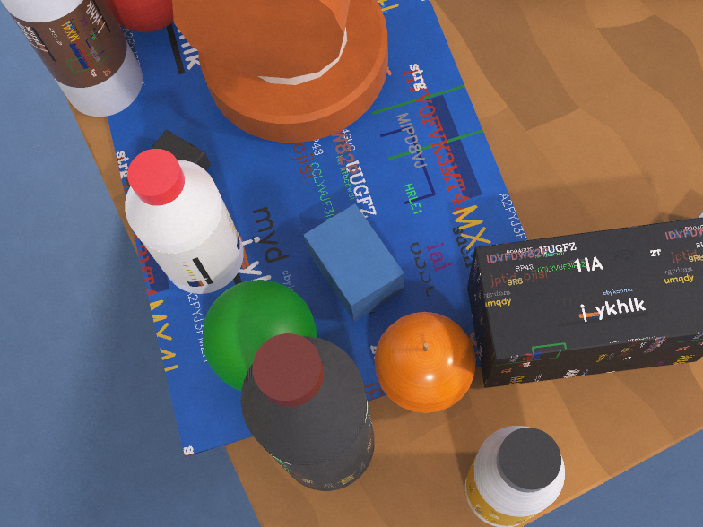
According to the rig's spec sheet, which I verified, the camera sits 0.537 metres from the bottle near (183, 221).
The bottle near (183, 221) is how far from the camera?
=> According to the information above, 0.537 metres.
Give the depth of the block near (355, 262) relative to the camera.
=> It's 0.594 metres away.
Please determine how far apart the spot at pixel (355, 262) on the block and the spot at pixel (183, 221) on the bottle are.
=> I get 0.124 metres.
